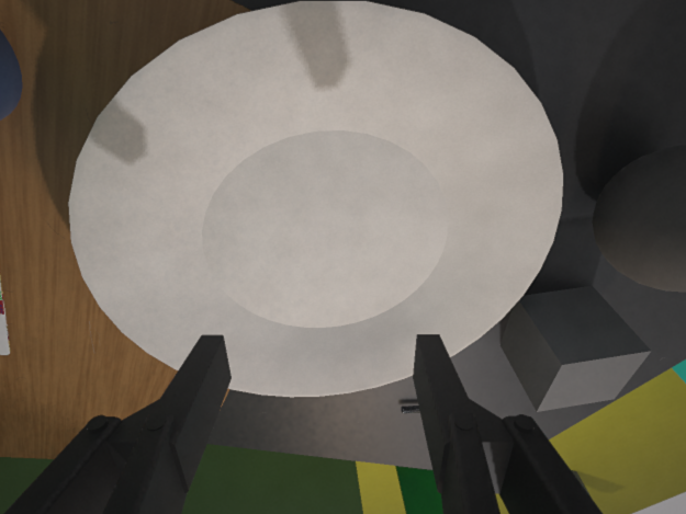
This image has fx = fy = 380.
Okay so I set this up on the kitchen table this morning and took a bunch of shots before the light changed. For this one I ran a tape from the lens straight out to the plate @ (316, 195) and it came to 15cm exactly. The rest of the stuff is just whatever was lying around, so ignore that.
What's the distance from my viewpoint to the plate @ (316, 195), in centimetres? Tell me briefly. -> The depth is 15cm.
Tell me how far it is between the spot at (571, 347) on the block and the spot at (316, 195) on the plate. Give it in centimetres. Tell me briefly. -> Straight line: 14.6cm.
